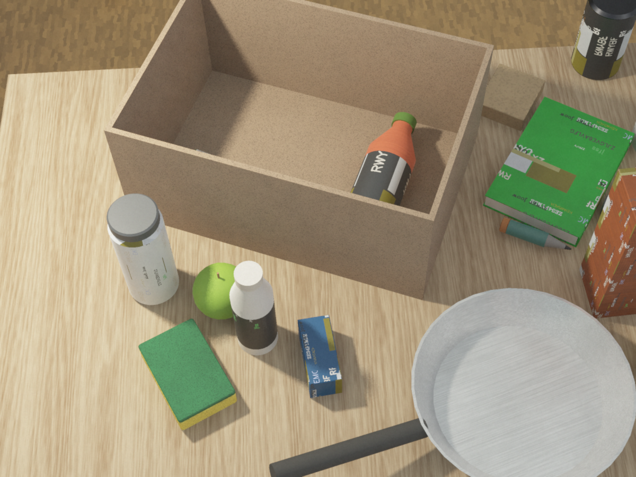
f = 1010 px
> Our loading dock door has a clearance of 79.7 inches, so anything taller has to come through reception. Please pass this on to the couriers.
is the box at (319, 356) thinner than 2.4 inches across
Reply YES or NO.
YES.
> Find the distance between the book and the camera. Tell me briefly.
Somewhere near 49.7 inches.
